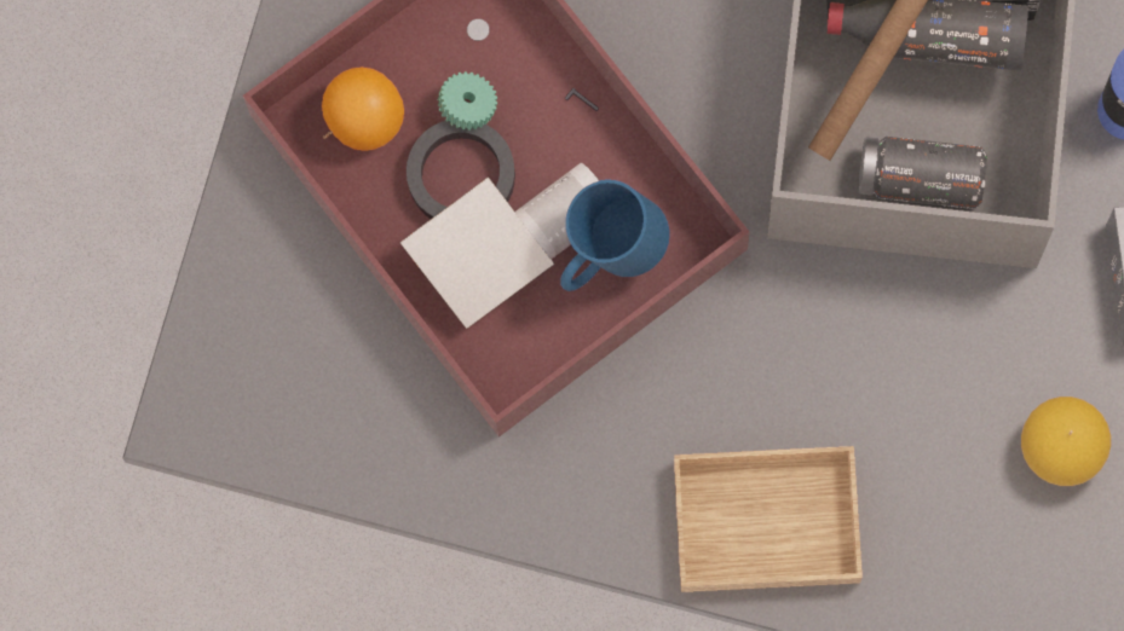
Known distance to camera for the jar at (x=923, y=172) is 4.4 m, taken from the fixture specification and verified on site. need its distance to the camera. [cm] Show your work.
Depth ~ 440.0 cm (given)
No estimate is needed, so the answer is 440.0 cm.
